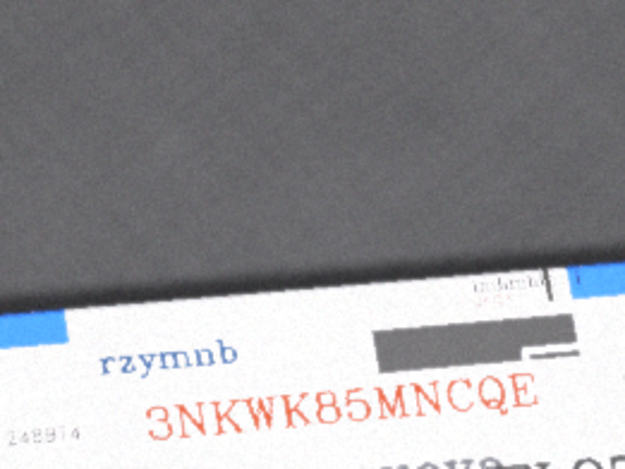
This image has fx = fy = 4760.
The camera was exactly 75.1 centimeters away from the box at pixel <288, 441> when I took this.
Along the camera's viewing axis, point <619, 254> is 81.3 centimeters out.
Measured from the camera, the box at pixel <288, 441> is 75.1 centimeters away.
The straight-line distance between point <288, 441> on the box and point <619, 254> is 8.9 centimeters.
